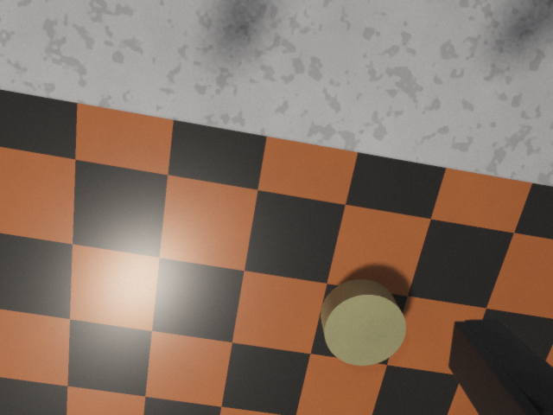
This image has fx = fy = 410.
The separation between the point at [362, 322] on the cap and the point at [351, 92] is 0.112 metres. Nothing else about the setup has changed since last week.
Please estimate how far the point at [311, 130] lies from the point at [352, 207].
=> I get 0.044 metres.
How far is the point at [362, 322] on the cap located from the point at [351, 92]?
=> Straight line: 0.112 metres.
